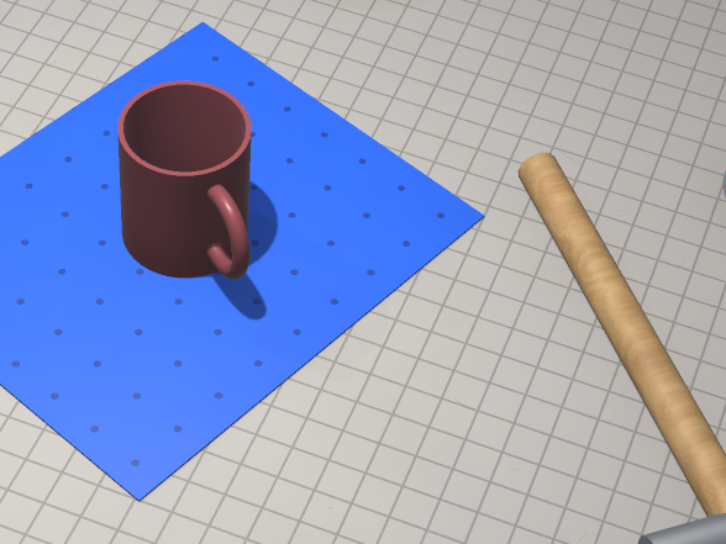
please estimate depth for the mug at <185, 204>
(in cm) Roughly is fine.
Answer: about 108cm
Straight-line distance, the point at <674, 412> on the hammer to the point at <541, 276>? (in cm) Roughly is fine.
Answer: about 13cm
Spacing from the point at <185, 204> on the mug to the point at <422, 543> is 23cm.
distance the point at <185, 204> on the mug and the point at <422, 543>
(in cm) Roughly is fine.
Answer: 23cm
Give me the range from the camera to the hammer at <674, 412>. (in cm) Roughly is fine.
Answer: about 107cm
